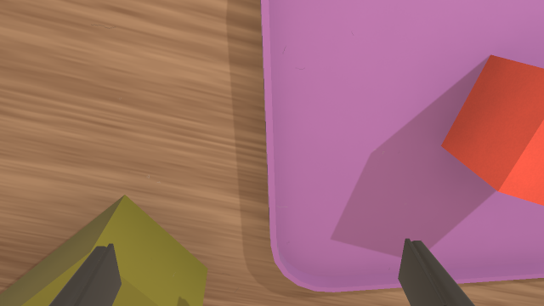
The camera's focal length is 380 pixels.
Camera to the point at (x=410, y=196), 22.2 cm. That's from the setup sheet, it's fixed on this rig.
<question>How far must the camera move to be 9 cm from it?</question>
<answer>It works out to 13.2 cm.</answer>
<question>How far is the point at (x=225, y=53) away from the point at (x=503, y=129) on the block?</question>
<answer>13.3 cm</answer>
